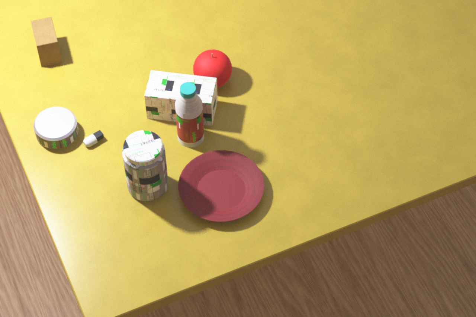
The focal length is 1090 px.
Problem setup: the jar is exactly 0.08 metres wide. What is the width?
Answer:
0.08 metres
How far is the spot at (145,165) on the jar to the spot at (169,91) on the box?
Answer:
Roughly 0.23 metres
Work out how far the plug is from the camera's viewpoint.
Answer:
Roughly 2.25 metres
